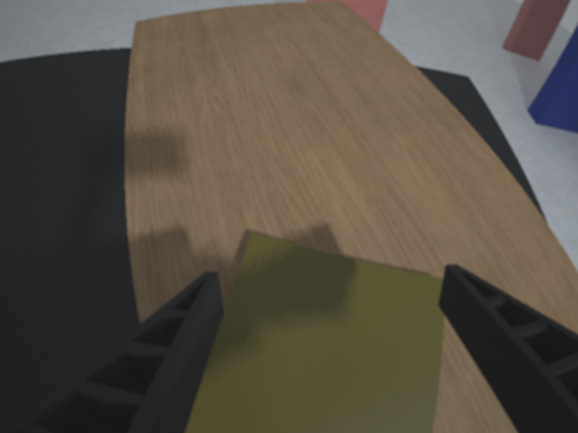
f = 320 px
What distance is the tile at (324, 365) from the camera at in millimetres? 123 mm.
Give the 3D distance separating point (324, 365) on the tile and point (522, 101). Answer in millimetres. 2126 mm.
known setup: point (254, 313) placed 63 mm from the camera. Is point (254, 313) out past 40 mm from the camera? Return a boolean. True
